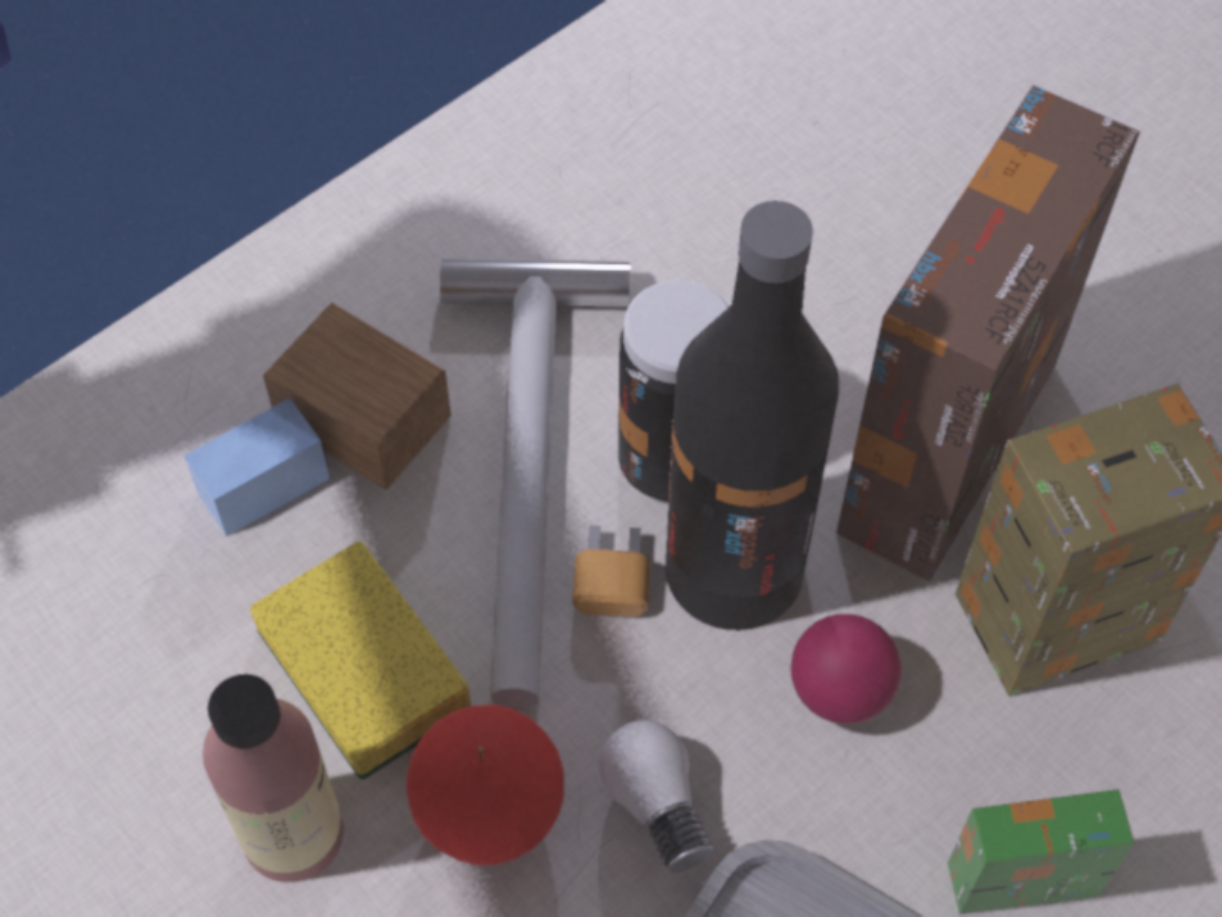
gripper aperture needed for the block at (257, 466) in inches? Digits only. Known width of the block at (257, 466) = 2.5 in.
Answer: 2.5
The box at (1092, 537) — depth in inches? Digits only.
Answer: 32.1
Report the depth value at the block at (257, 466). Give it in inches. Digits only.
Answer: 37.8
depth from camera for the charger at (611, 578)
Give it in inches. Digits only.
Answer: 37.4
